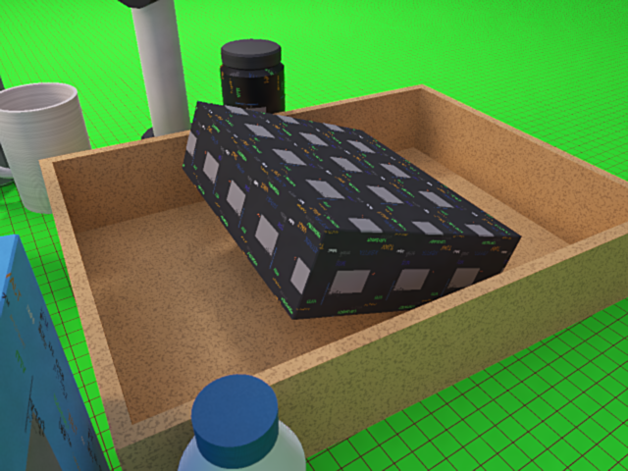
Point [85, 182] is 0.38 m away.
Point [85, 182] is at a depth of 0.38 m.
